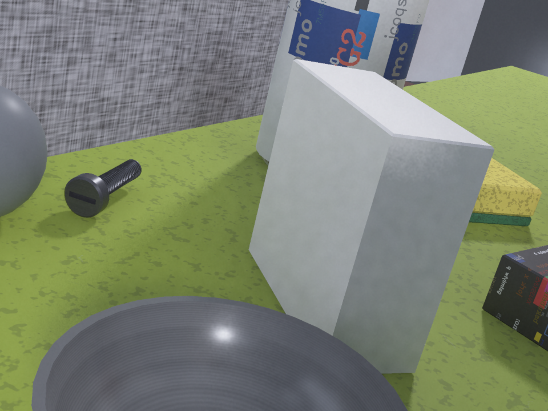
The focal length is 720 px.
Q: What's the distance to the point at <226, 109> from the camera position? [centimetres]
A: Around 101 cm.
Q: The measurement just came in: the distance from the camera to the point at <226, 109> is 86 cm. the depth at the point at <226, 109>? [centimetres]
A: No need to estimate: it's 86 cm.
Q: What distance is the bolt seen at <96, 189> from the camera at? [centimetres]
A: That's 27 cm.
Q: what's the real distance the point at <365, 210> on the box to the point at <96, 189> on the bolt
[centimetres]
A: I get 12 cm.
